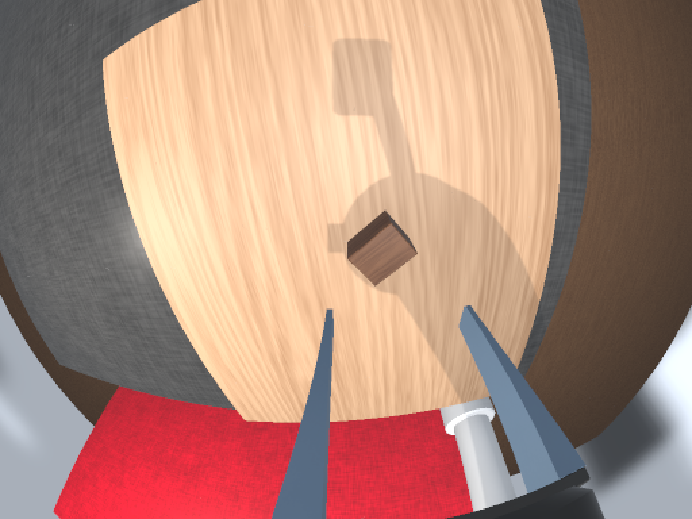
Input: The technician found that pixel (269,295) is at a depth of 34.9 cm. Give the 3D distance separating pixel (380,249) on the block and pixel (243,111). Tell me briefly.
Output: 20.8 cm
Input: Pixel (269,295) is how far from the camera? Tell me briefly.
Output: 34.9 cm, going by the figure you gave.
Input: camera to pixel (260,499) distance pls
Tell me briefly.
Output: 50.5 cm.
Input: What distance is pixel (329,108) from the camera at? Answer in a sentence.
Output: That's 24.8 cm.
